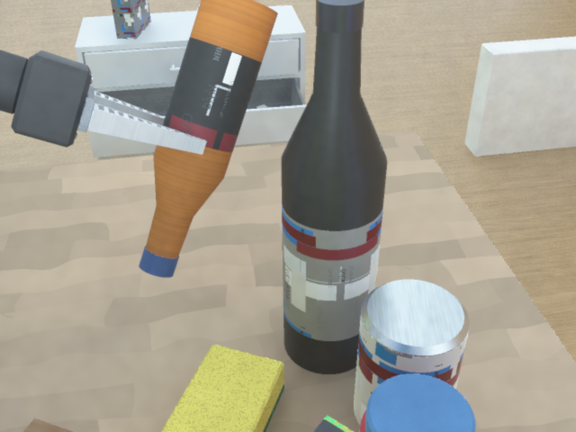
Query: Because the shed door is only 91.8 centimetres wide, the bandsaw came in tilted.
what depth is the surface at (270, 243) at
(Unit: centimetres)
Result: 69.1
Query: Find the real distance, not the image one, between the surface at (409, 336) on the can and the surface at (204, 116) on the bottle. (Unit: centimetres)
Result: 22.2
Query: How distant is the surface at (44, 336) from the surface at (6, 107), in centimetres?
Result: 21.8
